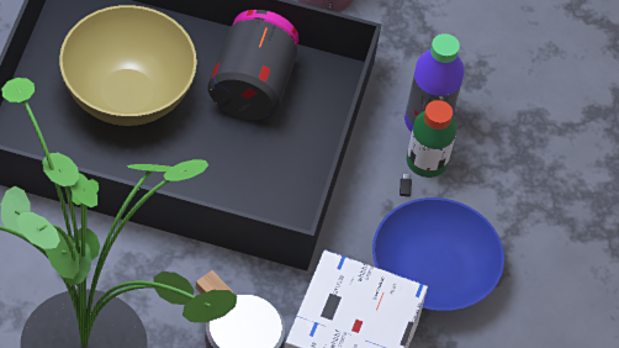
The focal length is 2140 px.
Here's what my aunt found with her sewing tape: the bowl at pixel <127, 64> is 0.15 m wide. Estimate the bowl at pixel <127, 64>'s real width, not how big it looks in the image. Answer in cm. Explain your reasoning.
Physical span ≈ 15.0 cm (as stated)
There's nothing to calculate: the width is 15.0 cm.
